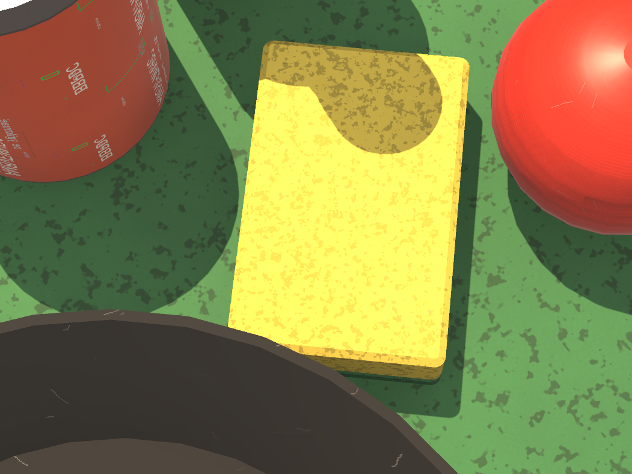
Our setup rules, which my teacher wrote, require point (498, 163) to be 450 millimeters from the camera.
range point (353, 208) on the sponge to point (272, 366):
57 millimeters.
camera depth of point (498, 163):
483 millimeters.
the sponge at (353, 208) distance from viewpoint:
452 millimeters.
